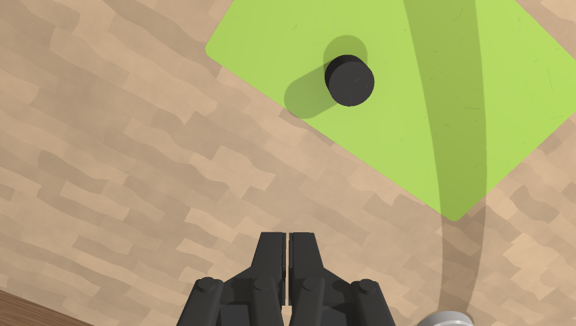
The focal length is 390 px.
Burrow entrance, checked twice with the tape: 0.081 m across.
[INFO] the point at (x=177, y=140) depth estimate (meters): 0.437
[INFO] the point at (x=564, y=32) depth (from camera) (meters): 0.404
